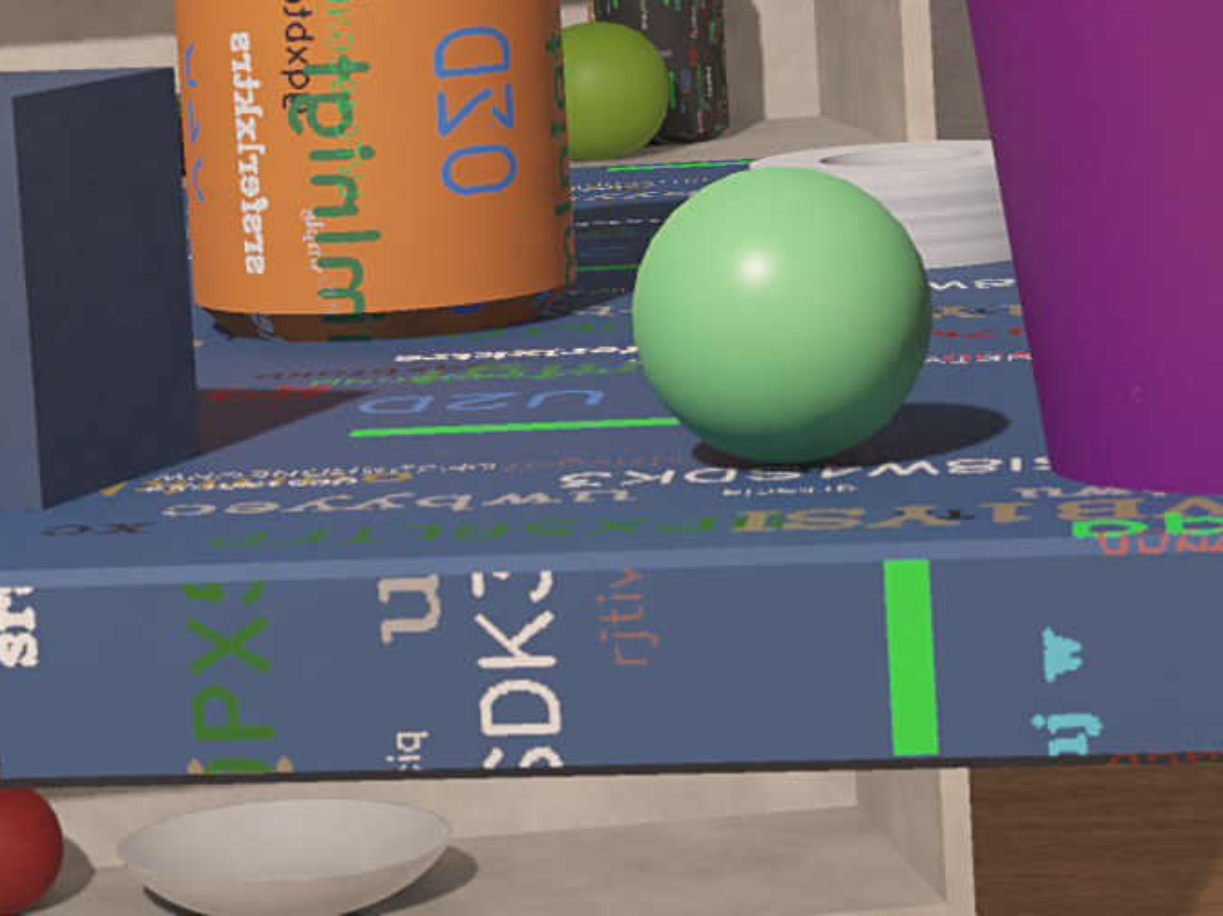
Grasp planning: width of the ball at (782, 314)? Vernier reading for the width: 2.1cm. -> From what you told me, 2.1cm.
